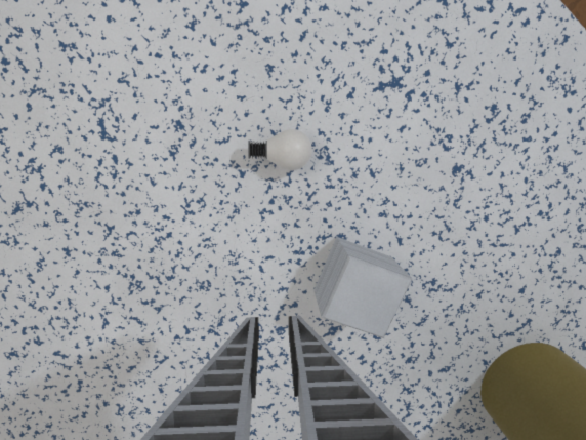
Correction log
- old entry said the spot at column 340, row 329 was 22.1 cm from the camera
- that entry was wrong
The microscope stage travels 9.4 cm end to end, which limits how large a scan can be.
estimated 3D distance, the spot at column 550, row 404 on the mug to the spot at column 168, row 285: 26.2 cm.
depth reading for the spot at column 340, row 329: 28 cm.
